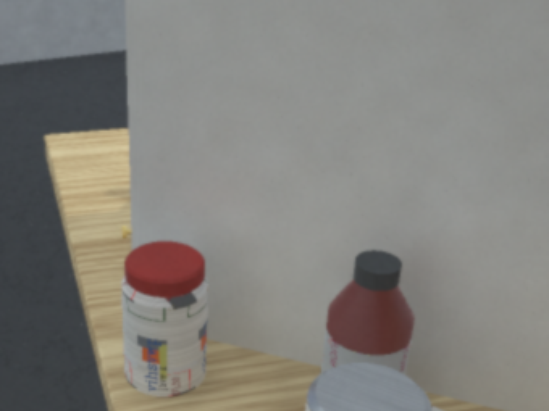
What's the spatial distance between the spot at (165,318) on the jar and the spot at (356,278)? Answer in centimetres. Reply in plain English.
Around 13.5 cm.
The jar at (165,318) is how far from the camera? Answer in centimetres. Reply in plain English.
59.3 cm, roughly.
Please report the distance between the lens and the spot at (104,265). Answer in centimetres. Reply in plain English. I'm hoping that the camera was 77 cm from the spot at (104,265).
79.4 cm or so.
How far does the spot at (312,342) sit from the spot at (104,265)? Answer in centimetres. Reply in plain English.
Somewhere around 22.9 cm.
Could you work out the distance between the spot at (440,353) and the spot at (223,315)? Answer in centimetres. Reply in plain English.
Approximately 16.9 cm.
